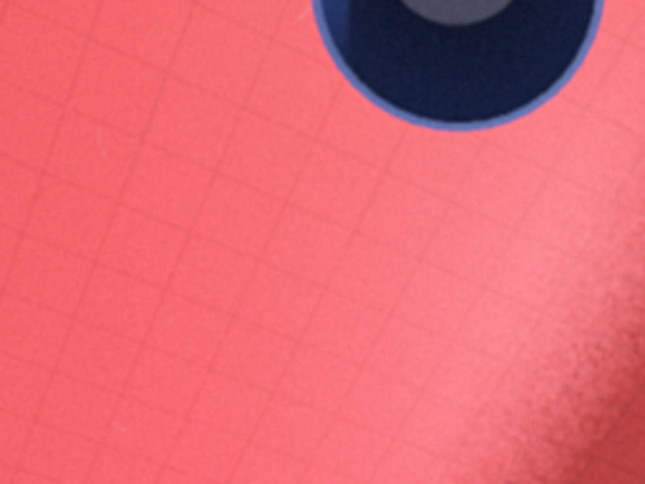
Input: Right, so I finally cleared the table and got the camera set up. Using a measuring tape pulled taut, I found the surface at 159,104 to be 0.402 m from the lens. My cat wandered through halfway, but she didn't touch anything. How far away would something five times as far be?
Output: 2.01 m
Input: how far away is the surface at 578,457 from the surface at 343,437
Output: 0.121 m
